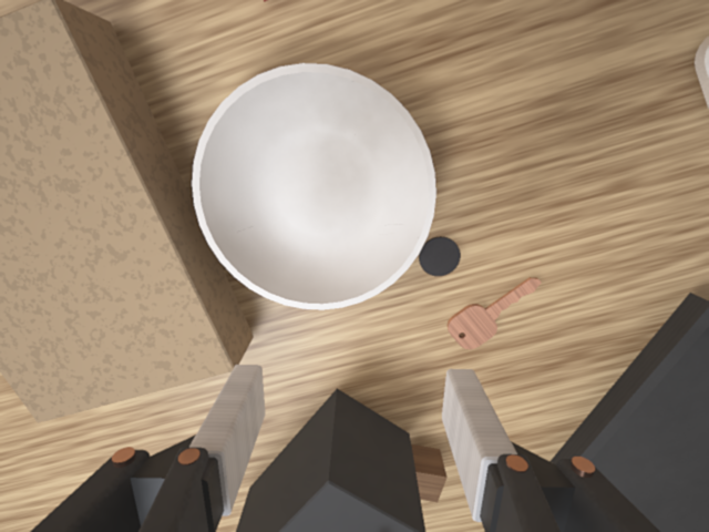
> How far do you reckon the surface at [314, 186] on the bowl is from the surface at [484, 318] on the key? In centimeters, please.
12
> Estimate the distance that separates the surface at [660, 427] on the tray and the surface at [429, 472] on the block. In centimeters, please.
15
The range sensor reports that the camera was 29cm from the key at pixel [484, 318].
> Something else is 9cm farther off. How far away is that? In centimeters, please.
38
